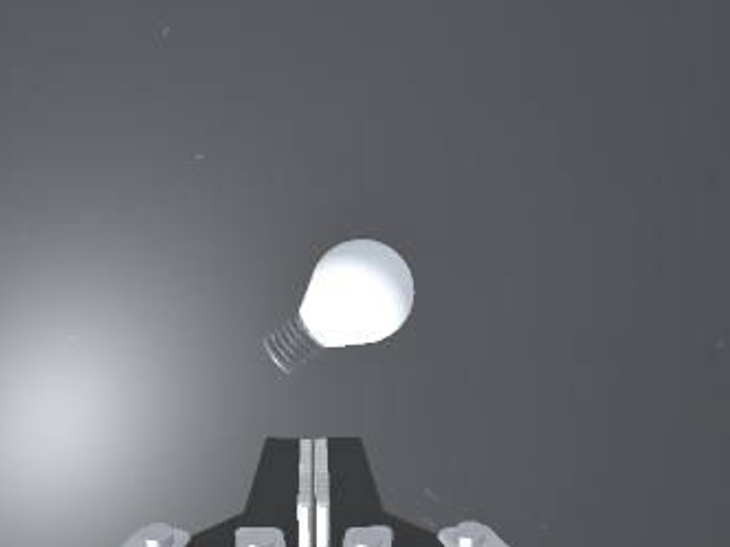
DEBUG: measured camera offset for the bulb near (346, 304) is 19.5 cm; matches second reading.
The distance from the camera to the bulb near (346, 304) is 19.5 cm.
